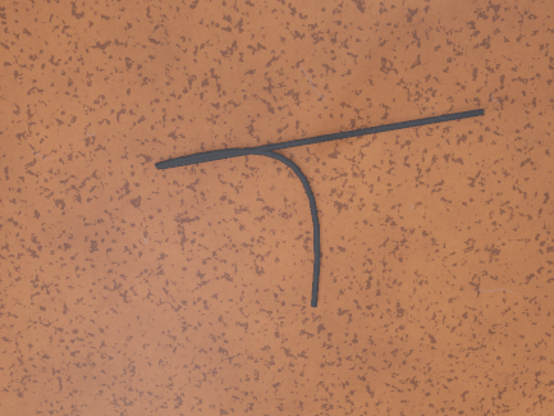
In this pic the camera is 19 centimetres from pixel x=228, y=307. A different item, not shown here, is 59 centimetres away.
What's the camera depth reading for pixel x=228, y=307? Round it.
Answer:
19 centimetres
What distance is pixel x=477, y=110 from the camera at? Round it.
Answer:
about 17 centimetres
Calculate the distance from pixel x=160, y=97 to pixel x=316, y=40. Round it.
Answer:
about 6 centimetres
